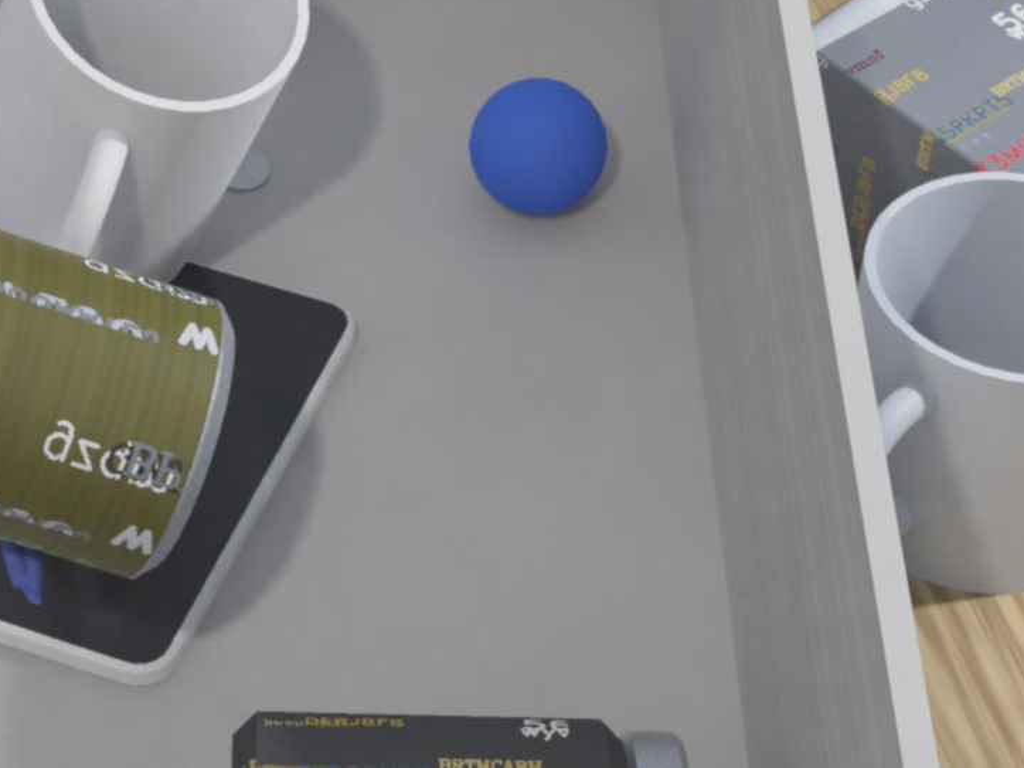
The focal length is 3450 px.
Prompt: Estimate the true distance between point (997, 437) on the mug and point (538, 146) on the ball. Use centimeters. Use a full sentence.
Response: The 3D distance between point (997, 437) on the mug and point (538, 146) on the ball comes to 18.5 cm.

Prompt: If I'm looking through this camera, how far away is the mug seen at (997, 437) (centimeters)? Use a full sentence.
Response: In camera coordinates, the mug seen at (997, 437) has a depth of 92.9 cm.

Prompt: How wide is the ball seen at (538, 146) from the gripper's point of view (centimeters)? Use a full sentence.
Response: The ball seen at (538, 146) measures 4.2 cm across.

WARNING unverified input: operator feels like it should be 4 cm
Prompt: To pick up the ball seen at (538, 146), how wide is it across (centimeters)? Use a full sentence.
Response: Width-wise, the ball seen at (538, 146) comes in at 4.2 cm.

